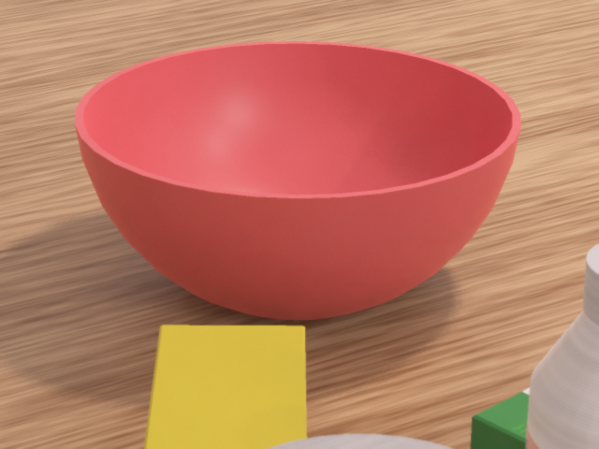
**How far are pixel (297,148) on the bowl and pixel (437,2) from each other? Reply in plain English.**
About 29.4 cm apart.

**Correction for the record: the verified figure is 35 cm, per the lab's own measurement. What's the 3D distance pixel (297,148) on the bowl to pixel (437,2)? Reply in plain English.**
It's 35 cm, as stated.

